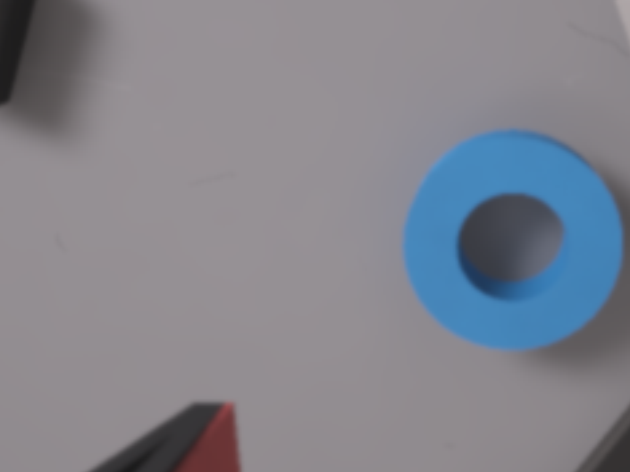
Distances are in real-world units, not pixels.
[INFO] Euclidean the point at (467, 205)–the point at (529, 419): 8 cm
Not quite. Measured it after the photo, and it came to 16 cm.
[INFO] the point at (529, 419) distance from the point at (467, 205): 16 cm
